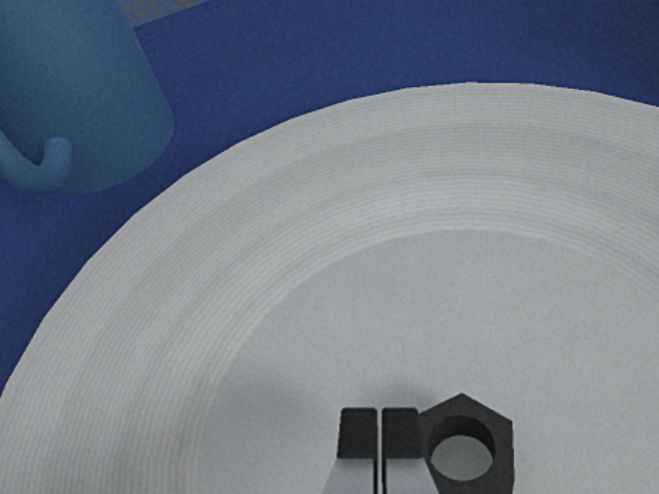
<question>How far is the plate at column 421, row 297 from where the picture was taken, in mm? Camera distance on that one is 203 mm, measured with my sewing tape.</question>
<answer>203</answer>
